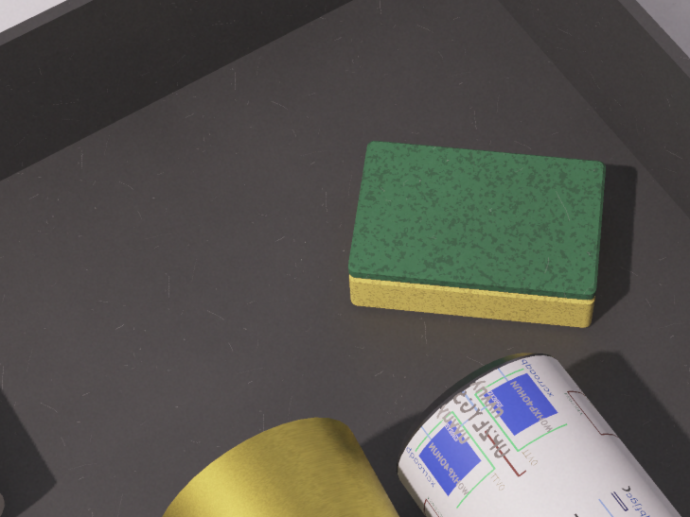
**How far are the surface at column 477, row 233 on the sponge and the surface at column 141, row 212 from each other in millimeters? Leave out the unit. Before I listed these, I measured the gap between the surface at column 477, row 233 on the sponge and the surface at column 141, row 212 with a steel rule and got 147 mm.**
147

